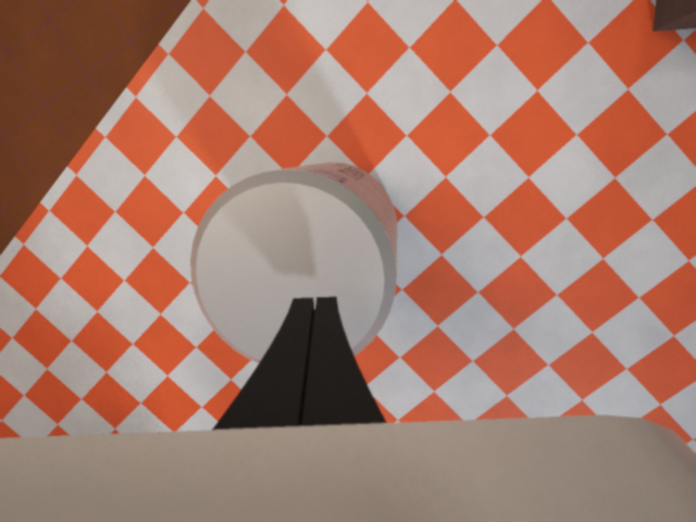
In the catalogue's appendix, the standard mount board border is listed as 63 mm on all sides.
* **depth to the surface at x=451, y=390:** 272 mm.
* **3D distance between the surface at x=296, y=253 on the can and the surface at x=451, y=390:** 173 mm.
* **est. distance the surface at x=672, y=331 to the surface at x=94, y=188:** 352 mm.
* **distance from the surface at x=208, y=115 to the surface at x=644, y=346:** 285 mm.
